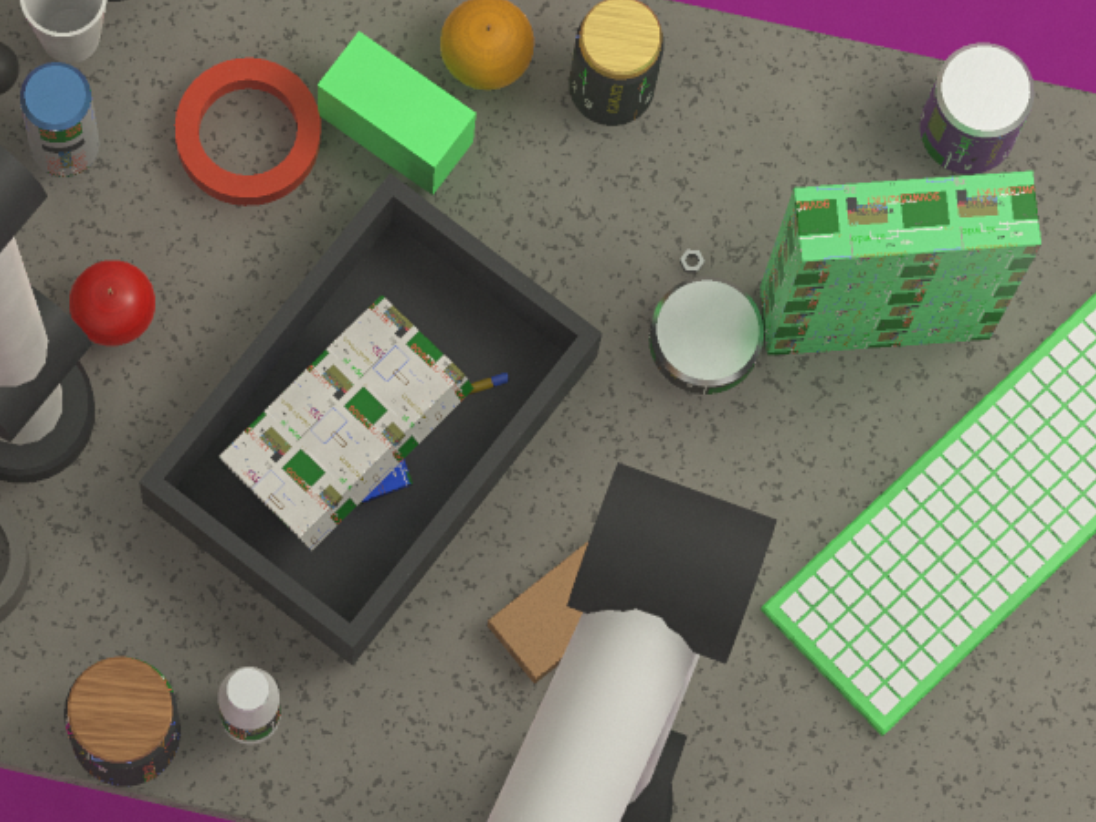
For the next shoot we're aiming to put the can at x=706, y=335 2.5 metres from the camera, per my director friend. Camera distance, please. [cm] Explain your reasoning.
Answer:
Physical span ≈ 8.5 cm
Edge pixels: (649, 336), (762, 336)
Span in the image = 762 − 649 = 113 px
Focal length ≈ 4800 px
Depth = focal length × physical span / span in the image = 4800 × 8.5 / 113 = 361.1 cm
